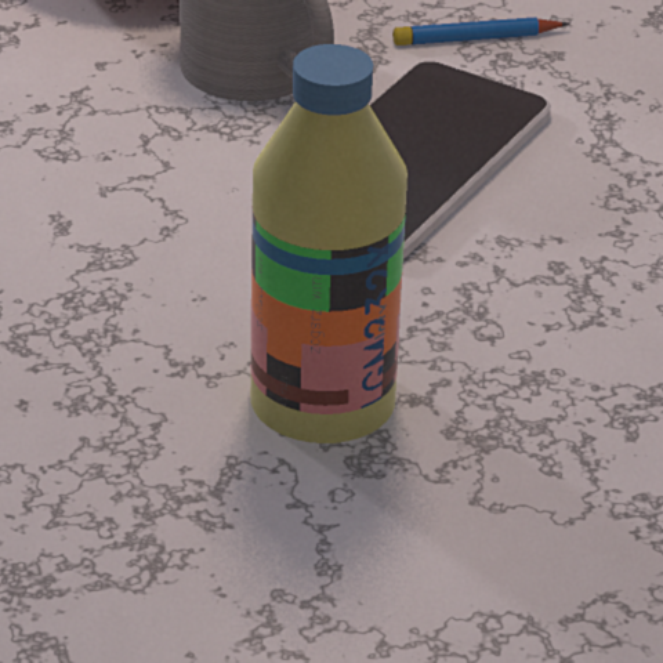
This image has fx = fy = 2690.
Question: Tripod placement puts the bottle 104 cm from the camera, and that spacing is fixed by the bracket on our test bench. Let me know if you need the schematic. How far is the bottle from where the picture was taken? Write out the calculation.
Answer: Distance from the camera = 104.0 cm (from the question)
Answer: 104.0 cm
